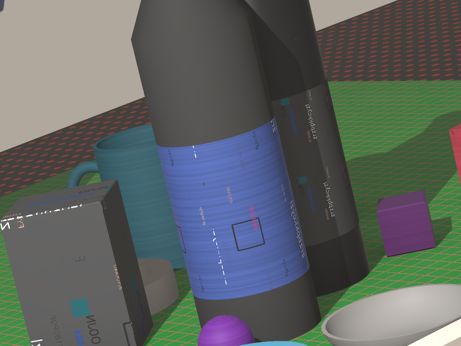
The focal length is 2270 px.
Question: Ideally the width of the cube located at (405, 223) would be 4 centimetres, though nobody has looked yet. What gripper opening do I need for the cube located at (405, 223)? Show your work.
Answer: Depth ≈ 176.9 cm
Opposite edges: (380, 228), (431, 218)
Apparent size = sqrt((431 - 380)^2 + (228 - 218)^2) = 52 px
Physical size = depth * apparent size / focal length = 176.9 * 52 / 2270 = 4.1 cm
